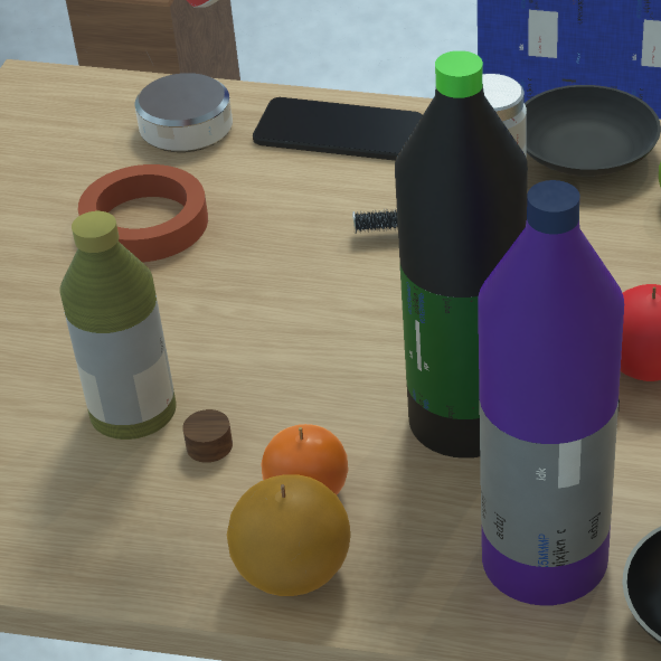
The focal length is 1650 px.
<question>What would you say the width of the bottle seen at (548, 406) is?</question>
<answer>About 8.4 cm.</answer>
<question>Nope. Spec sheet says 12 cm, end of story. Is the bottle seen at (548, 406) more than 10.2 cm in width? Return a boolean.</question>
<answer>True</answer>
